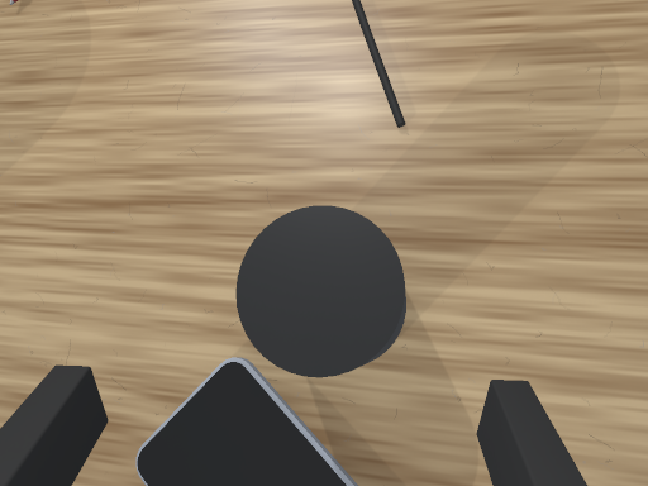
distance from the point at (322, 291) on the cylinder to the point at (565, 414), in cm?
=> about 12.7 centimetres
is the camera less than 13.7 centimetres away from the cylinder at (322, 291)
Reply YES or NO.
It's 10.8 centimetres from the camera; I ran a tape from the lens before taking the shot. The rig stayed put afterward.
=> YES
